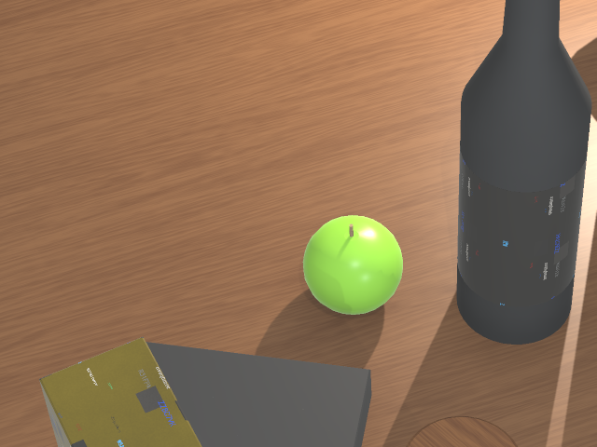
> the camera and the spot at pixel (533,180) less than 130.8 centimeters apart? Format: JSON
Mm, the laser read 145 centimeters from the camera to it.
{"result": false}
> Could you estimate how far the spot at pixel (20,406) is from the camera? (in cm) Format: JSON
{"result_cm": 160.4}
